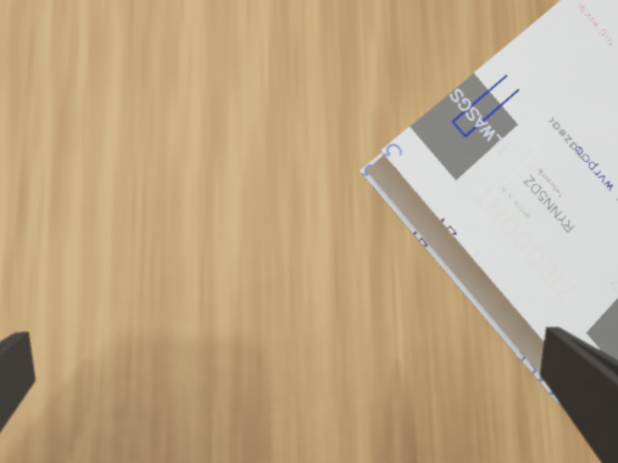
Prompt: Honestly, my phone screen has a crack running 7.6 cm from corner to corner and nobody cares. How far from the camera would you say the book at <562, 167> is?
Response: about 22.1 cm

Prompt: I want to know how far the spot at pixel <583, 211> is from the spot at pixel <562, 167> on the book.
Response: about 1.8 cm

